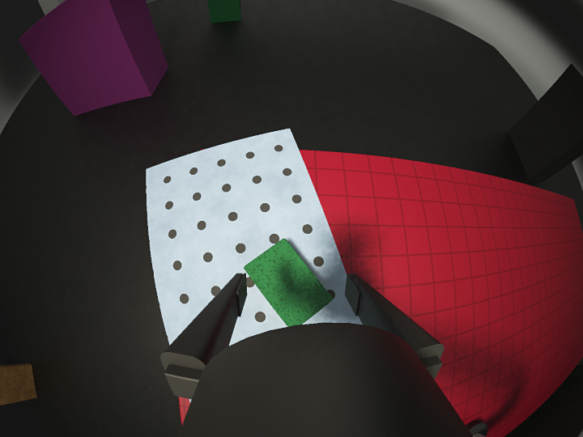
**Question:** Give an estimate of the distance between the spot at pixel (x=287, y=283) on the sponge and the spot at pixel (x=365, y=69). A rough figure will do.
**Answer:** ~174 cm

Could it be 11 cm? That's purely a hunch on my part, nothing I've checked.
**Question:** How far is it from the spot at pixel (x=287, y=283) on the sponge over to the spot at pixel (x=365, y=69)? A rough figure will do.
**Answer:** ~174 cm

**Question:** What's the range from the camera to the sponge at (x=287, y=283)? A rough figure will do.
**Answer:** ~27 cm

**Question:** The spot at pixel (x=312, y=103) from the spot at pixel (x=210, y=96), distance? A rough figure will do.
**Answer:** ~63 cm

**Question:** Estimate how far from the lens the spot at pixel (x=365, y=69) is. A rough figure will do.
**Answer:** ~141 cm

